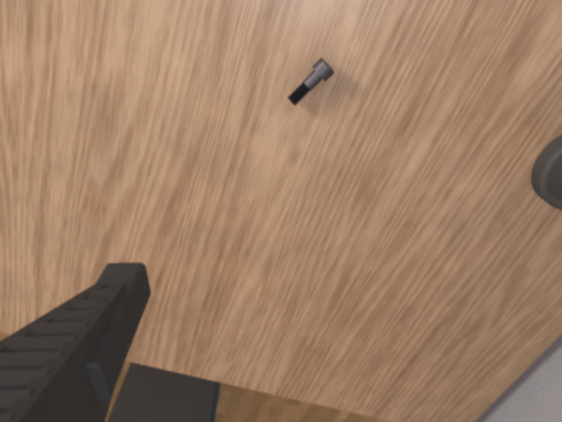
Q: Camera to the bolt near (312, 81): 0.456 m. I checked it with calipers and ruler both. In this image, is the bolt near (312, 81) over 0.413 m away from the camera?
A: yep
